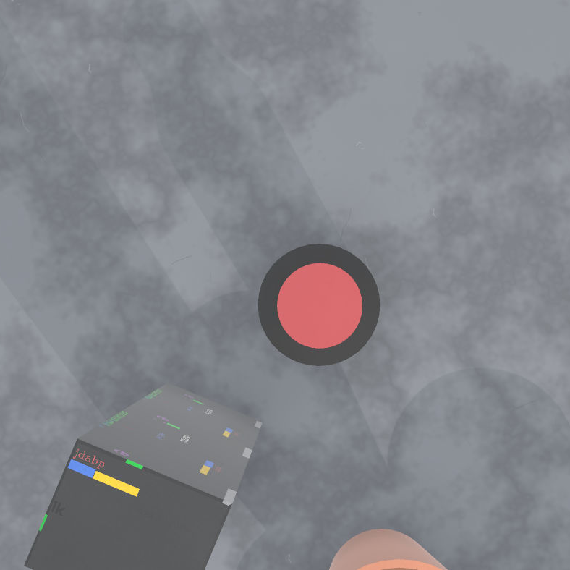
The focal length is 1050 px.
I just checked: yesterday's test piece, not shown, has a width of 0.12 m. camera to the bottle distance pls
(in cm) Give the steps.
True size ≈ 4.5 cm
Opposite edges: (276, 262), (361, 347)
Size in the image = sqrt((361 - 276)^2 + (347 - 262)^2) = 120 px
Depth = focal length * true size / size in the image = 1050 * 4.5 / 120 = 39.4 cm
